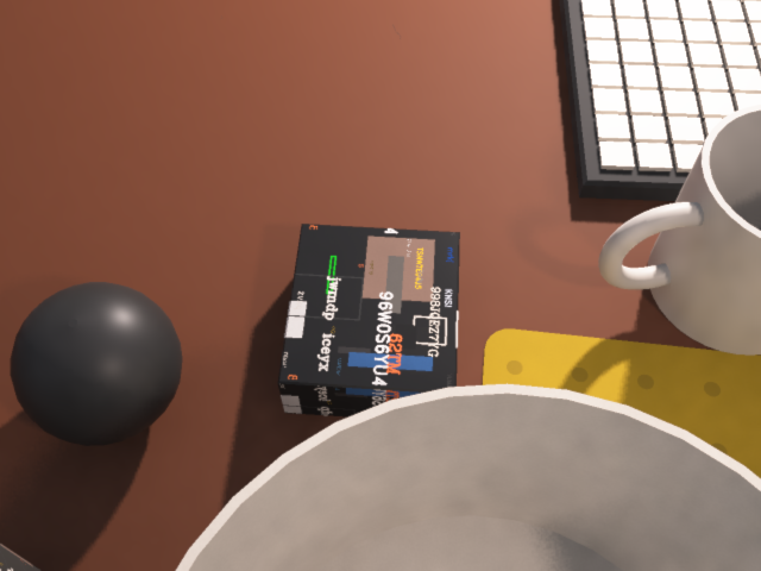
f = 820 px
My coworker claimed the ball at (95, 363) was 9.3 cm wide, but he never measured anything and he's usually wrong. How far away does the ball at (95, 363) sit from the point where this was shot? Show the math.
Physical size ~ 6.4 cm
Endpoints: (36, 422), (156, 303)
Apparent size = sqrt((156 - 36)**2 + (422 - 303)**2) = 169 px
Depth = focal length * physical size / apparent size = 820 * 6.4 / 169 = 31.1 cm
